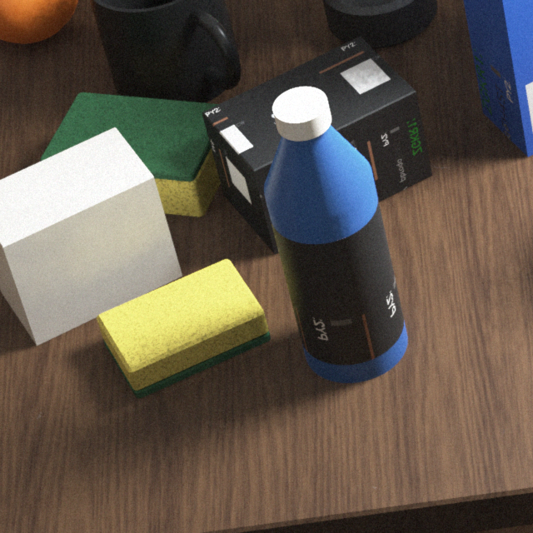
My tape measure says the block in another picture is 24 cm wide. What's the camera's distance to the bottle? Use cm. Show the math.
Real size ≈ 6.0 cm
Opposite edges: (278, 247), (382, 222)
Size in pixels = √((382 - 278)² + (247 - 222)²) = 107 px
Focal length ≈ 2730 px
Distance = focal length · real size / size in pixels = 2730 · 6.0 / 107 = 153.1 cm
